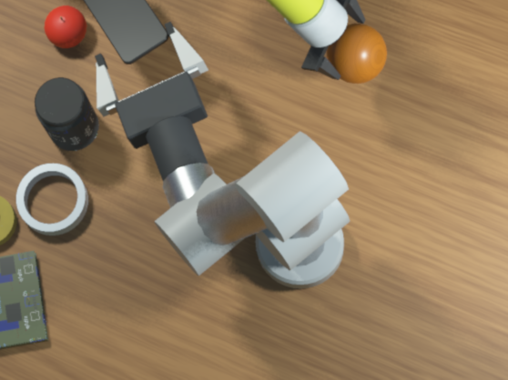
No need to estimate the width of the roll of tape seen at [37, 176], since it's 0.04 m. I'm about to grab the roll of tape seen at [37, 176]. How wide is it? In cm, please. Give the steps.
True span: about 4.0 cm (given)
No estimate is needed, so the answer is 4.0 cm.
